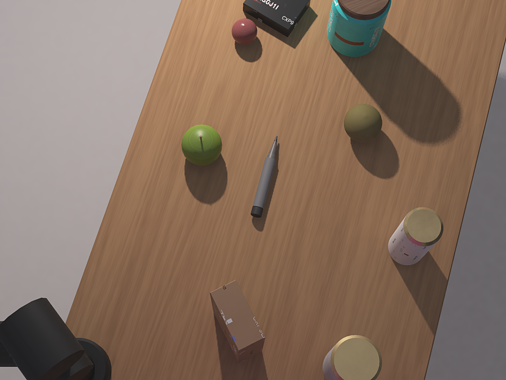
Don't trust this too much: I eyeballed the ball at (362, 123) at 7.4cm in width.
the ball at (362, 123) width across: 5.6cm
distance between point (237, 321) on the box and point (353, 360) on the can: 15.8cm
